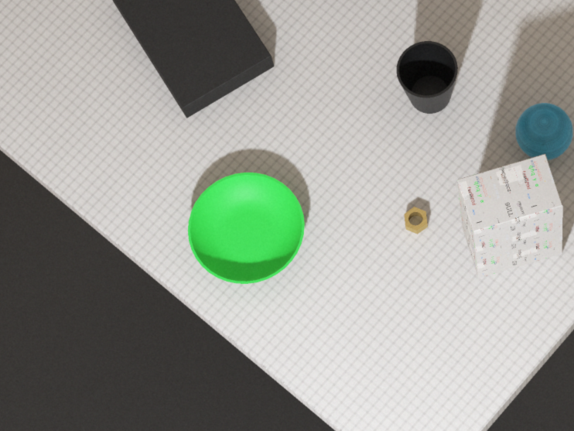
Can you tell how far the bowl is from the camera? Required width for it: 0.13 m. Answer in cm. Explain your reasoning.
Real size: about 13.5 cm
Opposite edges: (188, 228), (303, 228)
Size in pixels = 303 - 188 = 115 px
Focal length: about 2330 px
Distance from the camera = focal length * real size / size in pixels = 2330 * 13.5 / 115 = 273.5 cm
